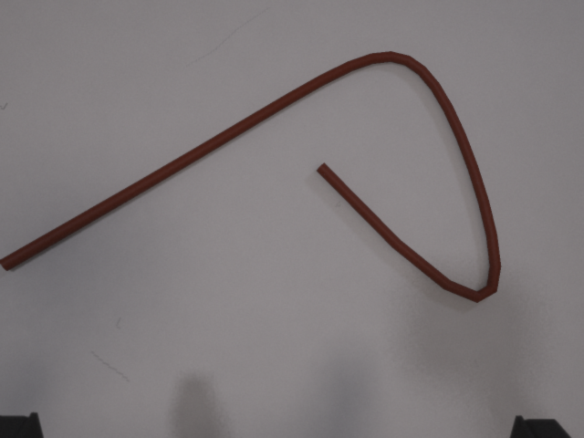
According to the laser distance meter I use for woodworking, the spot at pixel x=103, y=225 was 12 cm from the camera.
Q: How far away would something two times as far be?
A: 24 cm
